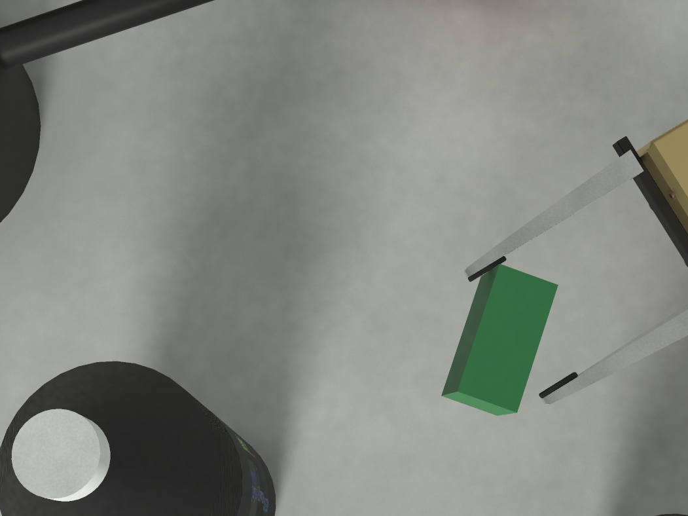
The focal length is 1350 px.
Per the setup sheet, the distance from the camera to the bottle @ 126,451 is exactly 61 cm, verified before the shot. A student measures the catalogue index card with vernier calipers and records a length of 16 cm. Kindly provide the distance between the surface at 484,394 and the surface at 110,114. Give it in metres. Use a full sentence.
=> A string stretched from the surface at 484,394 to the surface at 110,114 would measure 0.403 metres.
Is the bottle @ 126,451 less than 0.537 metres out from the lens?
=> nope
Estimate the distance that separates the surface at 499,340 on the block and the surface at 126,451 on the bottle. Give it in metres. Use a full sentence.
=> The distance from the surface at 499,340 on the block to the surface at 126,451 on the bottle is 0.264 metres.
